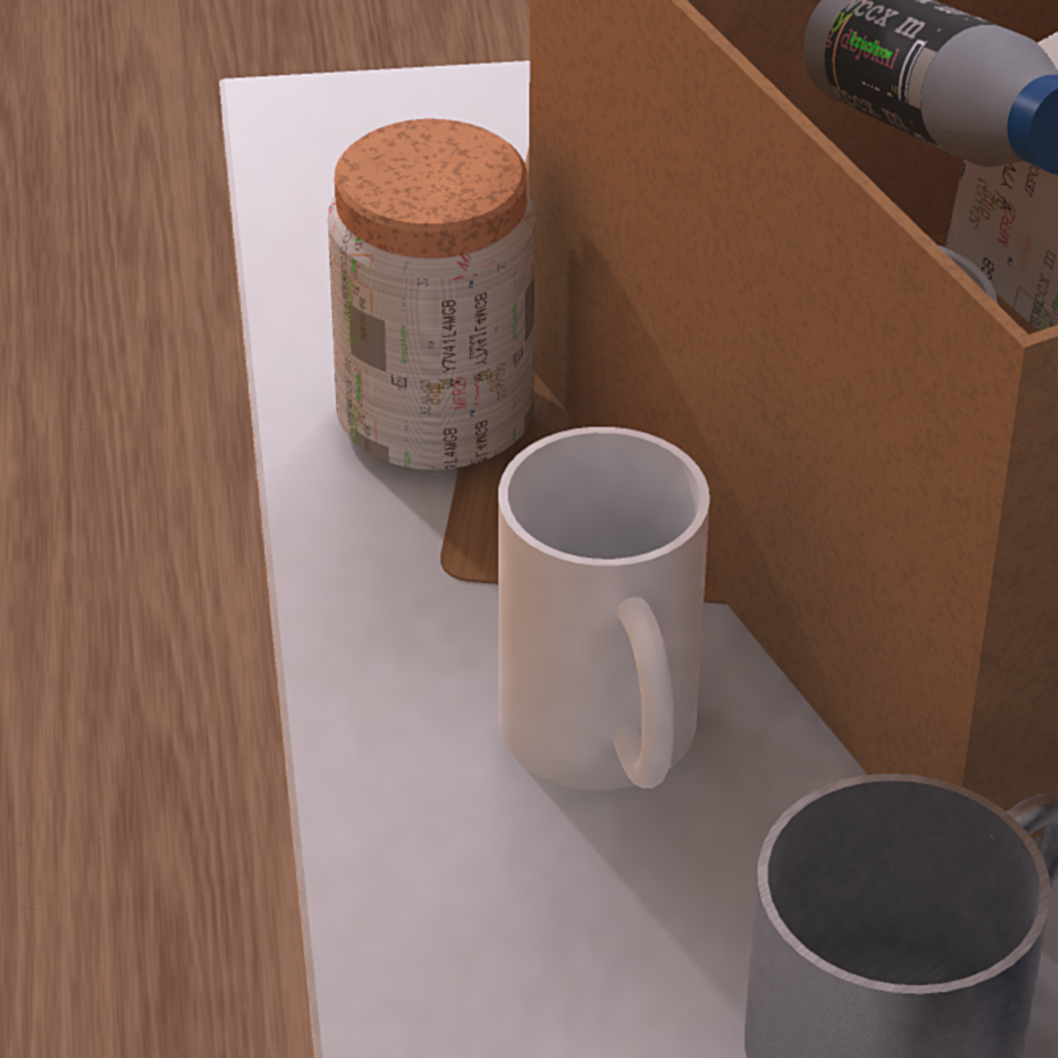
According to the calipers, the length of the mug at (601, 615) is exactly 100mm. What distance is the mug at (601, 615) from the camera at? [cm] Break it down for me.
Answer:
Actual size = 10.0 cm, as given
Edge pixels: (604, 427), (604, 790)
Size in the image = 790 − 427 = 363 px
Focal length ≈ 3120 px
Depth = focal length × actual size / size in the image = 3120 × 10.0 / 363 = 86.0 cm
